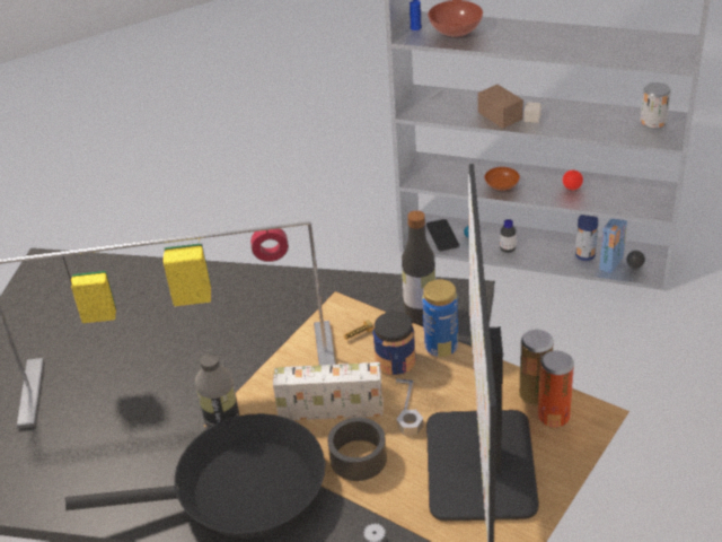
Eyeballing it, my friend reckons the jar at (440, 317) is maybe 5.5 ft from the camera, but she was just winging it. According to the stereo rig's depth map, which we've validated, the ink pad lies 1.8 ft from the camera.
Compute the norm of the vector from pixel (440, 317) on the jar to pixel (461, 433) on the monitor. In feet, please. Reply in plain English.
They're about 0.7 ft apart.

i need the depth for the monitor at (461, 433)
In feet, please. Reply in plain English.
Close to 6 ft.

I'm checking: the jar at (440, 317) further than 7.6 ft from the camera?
No.

